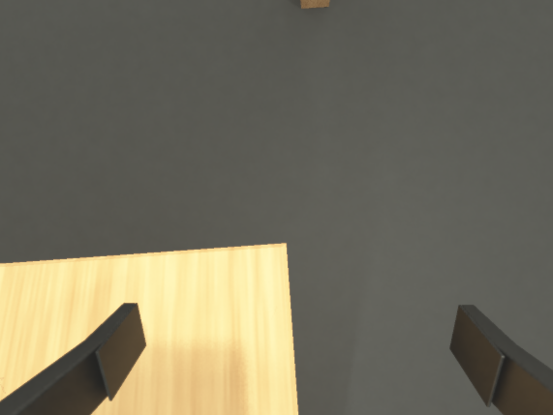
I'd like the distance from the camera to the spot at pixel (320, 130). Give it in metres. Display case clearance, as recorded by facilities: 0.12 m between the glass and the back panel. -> 0.95 m
